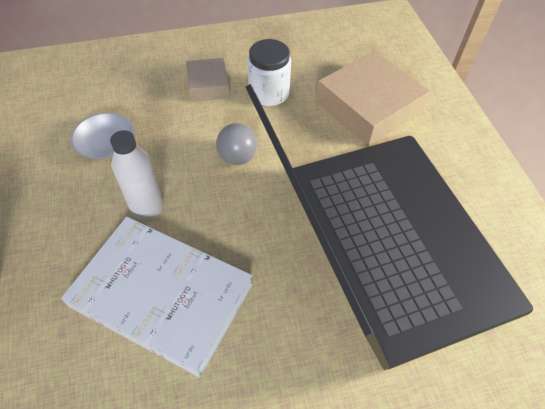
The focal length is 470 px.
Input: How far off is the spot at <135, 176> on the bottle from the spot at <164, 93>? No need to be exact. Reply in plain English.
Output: Going straight from the spot at <135, 176> on the bottle to the spot at <164, 93> covers 29 cm.
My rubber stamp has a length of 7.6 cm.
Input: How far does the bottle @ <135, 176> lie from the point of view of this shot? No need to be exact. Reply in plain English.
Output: Measured from the camera, the bottle @ <135, 176> is 62 cm away.
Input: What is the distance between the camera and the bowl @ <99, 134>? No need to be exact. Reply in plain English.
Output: Seen from the camera, the bowl @ <99, 134> lies at a depth of 80 cm.
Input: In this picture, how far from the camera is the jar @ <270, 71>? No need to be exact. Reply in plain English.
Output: The distance from the camera to the jar @ <270, 71> is 78 cm.
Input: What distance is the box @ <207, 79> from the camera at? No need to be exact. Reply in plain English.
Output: In camera coordinates, the box @ <207, 79> has a depth of 84 cm.
